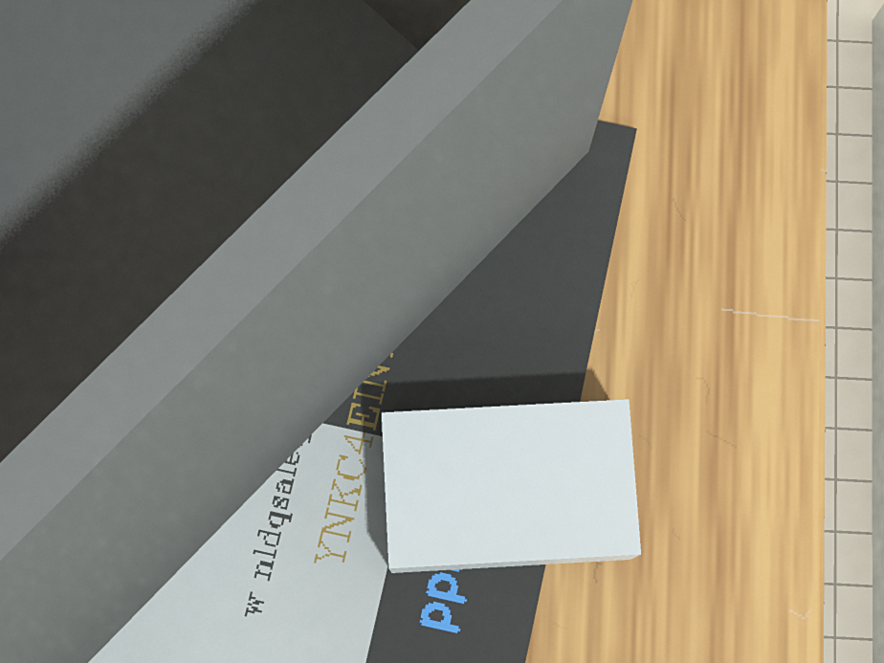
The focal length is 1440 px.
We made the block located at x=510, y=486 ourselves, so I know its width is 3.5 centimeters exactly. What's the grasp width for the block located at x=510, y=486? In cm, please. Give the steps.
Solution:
Physical size ≈ 3.5 cm (given)
So the width is 3.5 cm.
